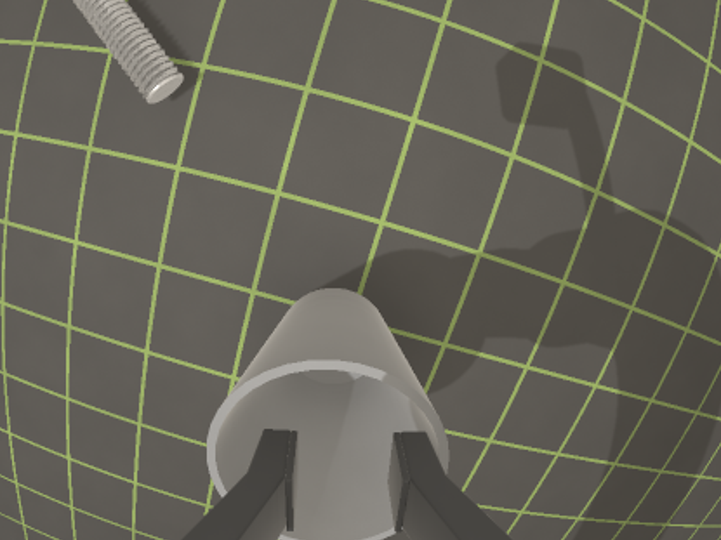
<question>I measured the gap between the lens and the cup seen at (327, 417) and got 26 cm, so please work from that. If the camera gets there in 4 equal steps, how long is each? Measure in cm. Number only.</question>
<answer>6.5</answer>
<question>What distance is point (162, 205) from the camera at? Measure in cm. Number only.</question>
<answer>26.2</answer>
